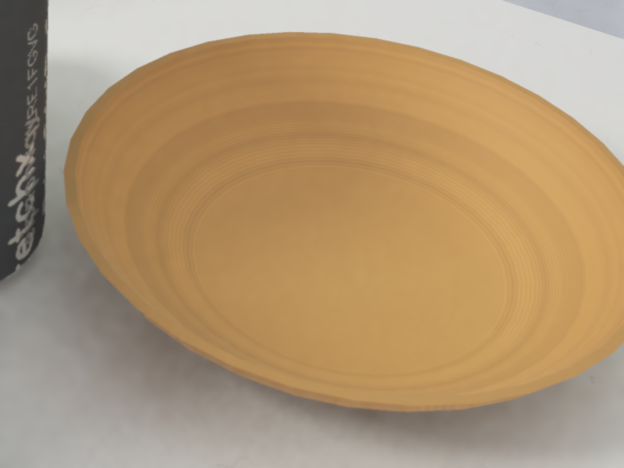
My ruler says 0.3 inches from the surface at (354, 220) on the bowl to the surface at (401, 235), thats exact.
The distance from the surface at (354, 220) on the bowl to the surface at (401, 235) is 0.3 inches.
